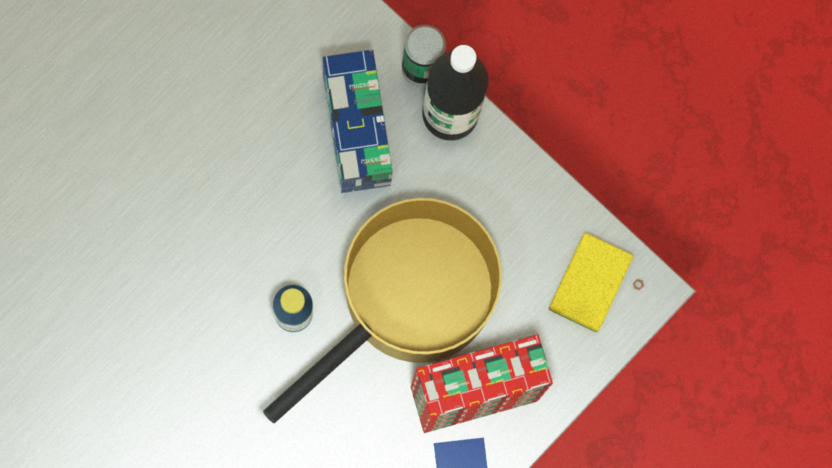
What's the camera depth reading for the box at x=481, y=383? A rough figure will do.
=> ~2.9 m
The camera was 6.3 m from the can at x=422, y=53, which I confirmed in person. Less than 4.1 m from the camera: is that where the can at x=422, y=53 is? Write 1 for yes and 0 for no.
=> 0
